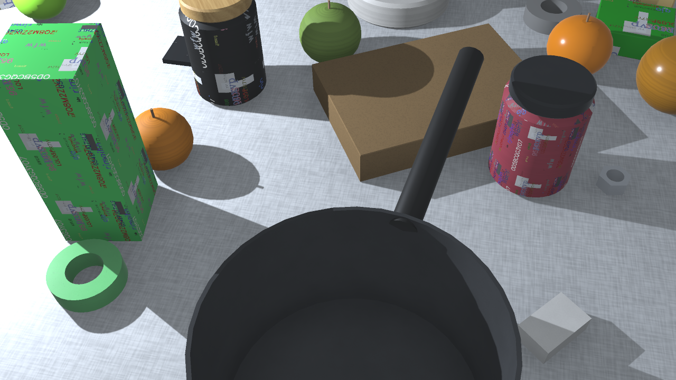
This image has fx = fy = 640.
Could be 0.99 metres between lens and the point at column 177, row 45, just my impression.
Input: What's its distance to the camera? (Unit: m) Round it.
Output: 0.77
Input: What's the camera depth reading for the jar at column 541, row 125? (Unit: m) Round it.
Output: 0.53
